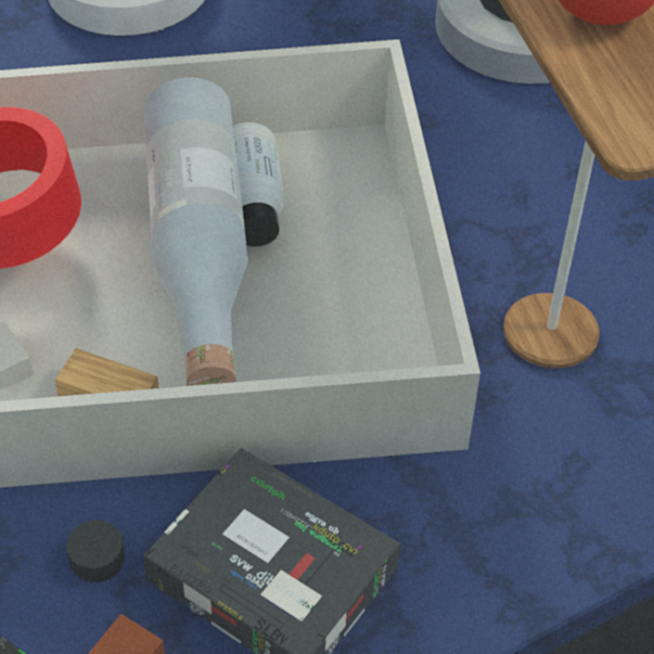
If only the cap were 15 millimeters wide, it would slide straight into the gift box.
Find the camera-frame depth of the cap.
Approximately 834 millimeters.
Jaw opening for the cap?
Approximately 31 millimeters.
